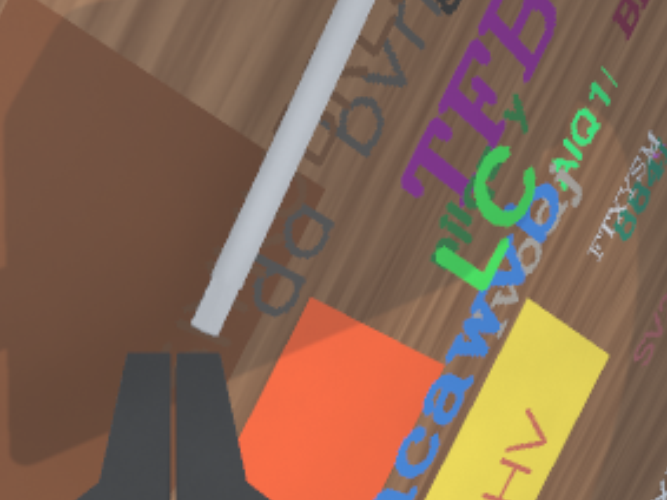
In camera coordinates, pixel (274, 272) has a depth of 130 mm.
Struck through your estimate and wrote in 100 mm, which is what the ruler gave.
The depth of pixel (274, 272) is 100 mm.
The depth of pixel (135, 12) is 74 mm.
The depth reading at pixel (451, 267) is 128 mm.
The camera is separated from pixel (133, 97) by 77 mm.
